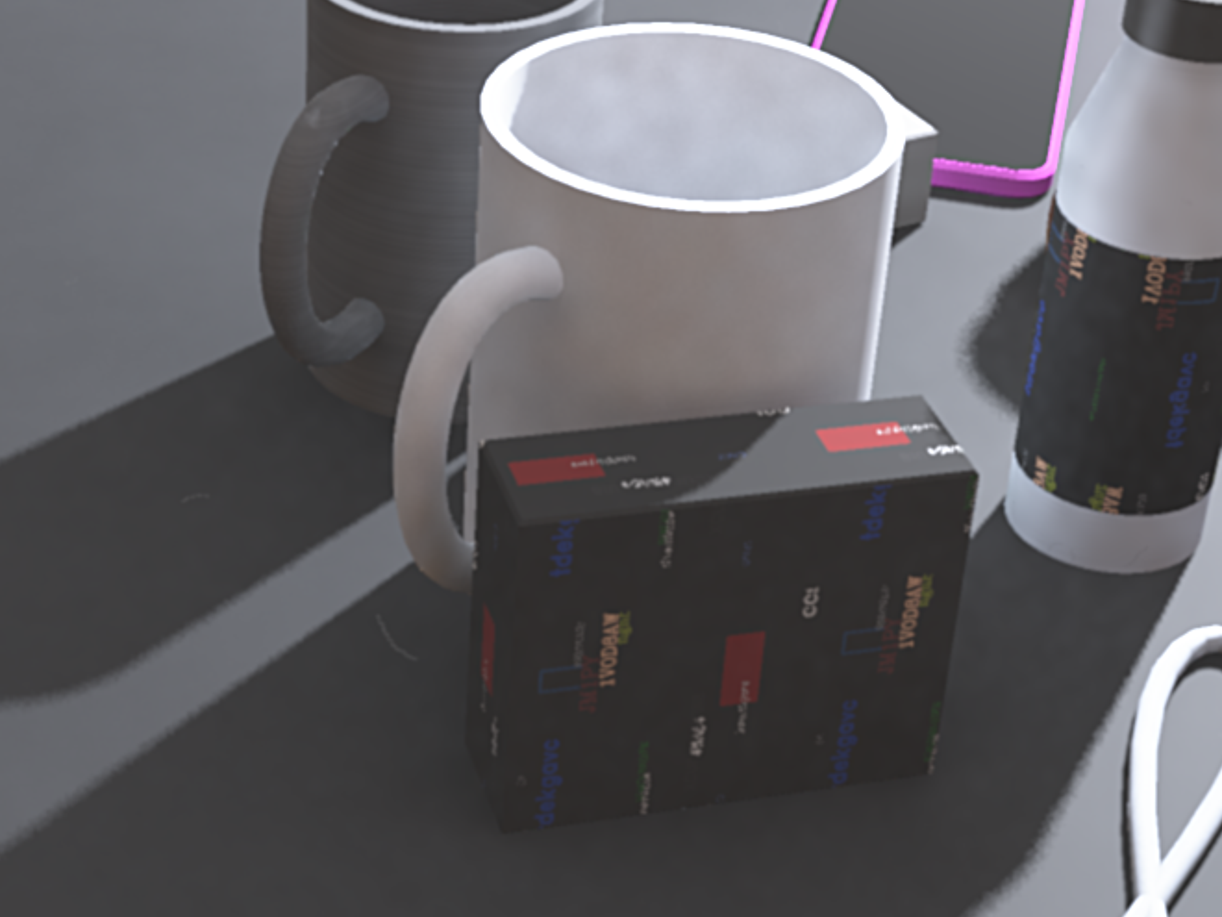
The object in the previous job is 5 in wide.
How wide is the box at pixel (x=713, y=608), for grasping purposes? 4 in.
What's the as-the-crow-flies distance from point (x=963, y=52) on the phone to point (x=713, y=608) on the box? 14 in.
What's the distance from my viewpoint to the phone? 33 in.
